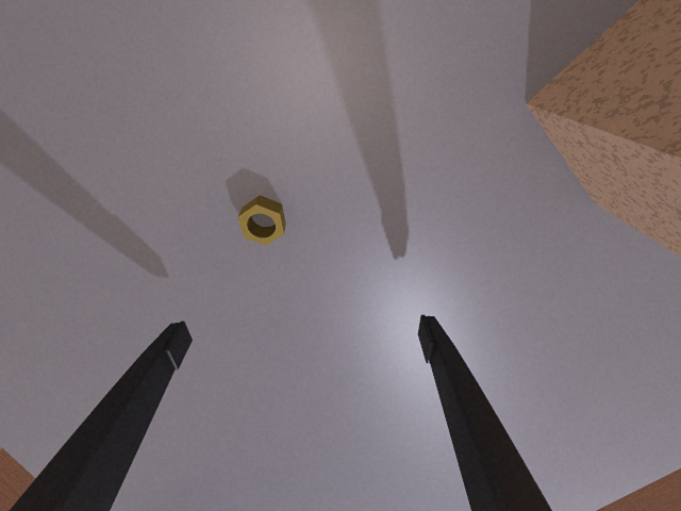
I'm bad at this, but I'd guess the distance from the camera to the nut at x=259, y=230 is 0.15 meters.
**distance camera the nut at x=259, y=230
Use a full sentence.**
The z-distance from the camera to the nut at x=259, y=230 is 0.13 meters.

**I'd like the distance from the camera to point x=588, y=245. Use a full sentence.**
Point x=588, y=245 is at a depth of 0.14 meters.

